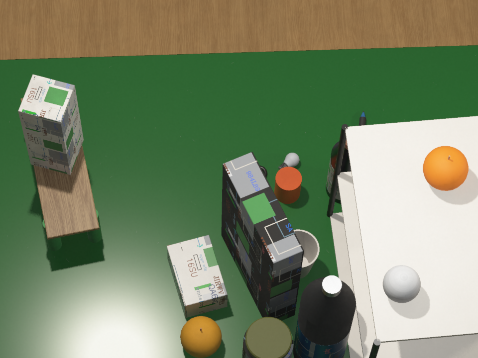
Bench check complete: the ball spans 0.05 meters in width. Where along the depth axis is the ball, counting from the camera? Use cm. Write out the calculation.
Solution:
Physical size = 5.0 cm (as stated)
Opposite edges: (383, 284), (420, 284)
Size in pixels = 420 - 383 = 37 px
Focal length ≈ 1510 px
Depth = focal length · physical size / size in pixels = 1510 · 5.0 / 37 = 204.1 cm
